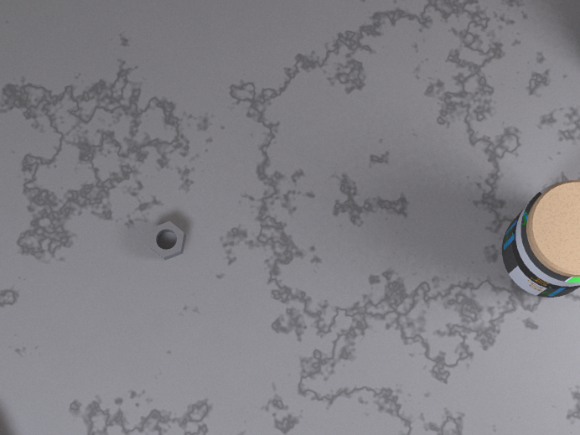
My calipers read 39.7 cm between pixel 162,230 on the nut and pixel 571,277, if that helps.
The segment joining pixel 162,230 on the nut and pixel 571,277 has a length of 39.7 cm.
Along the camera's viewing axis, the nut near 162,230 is 113.2 cm out.
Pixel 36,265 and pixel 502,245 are 46.1 cm apart.
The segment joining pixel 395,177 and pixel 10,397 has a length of 43.5 cm.
